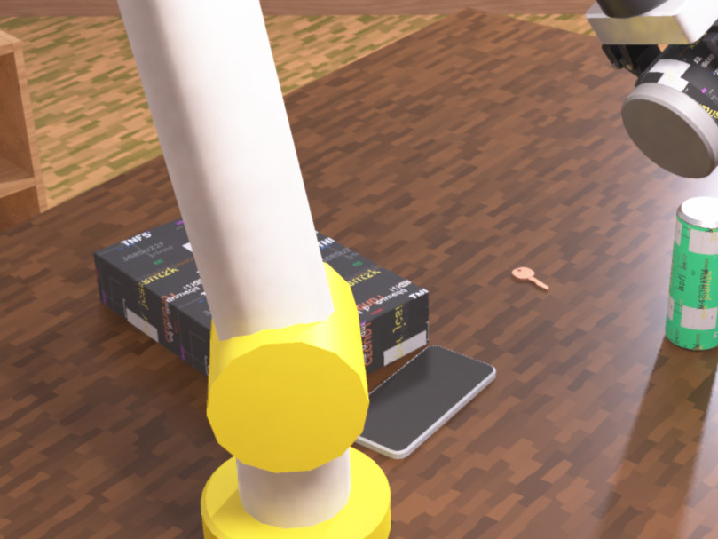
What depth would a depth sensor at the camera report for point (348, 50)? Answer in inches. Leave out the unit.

176.6

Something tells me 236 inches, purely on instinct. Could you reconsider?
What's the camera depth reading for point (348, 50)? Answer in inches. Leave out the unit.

176.6

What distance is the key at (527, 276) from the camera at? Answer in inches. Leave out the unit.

53.4

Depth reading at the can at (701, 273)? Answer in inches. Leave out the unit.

46.9

